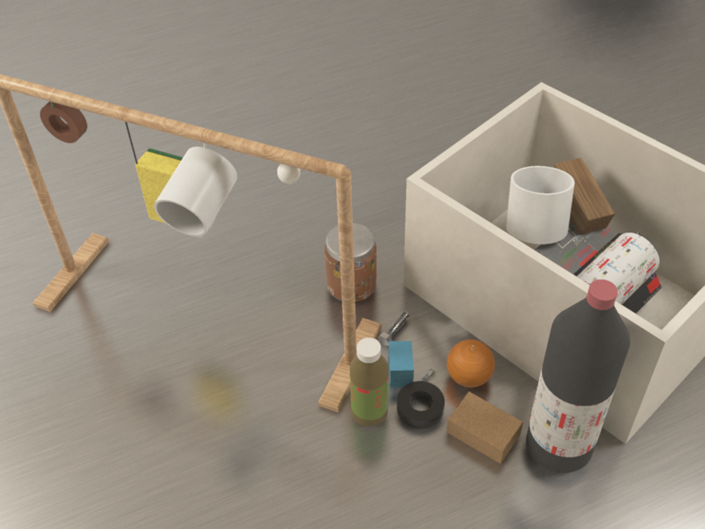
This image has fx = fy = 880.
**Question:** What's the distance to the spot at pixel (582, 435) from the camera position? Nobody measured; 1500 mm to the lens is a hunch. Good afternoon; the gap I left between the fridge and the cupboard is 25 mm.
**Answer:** 1075 mm

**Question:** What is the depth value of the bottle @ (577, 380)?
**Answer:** 993 mm

